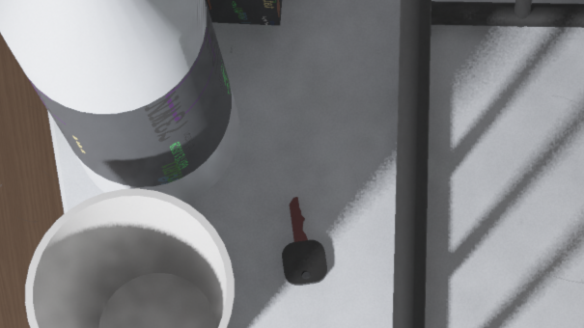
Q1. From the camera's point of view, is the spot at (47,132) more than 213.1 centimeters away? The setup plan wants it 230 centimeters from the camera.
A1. No.

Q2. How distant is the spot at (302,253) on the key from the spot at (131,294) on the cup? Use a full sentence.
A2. A straight line from the spot at (131,294) on the cup to the spot at (302,253) on the key would be 7.9 centimeters long.

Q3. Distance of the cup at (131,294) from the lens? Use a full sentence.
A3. The z-distance from the camera to the cup at (131,294) is 86.4 centimeters.

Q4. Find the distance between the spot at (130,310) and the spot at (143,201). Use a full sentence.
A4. Going straight from the spot at (130,310) to the spot at (143,201) covers 9.1 centimeters.

